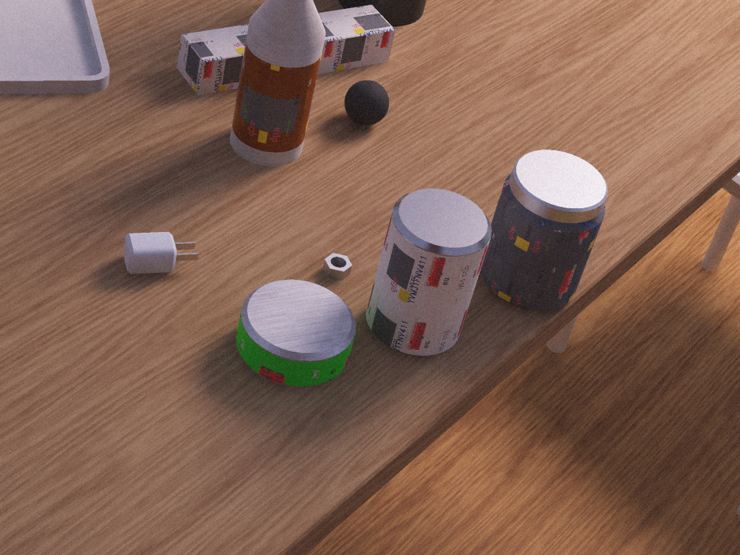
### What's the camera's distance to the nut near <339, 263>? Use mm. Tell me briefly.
Roughly 1227 mm.

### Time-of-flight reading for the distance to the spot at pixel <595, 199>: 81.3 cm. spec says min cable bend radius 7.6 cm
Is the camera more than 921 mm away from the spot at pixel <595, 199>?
Nope

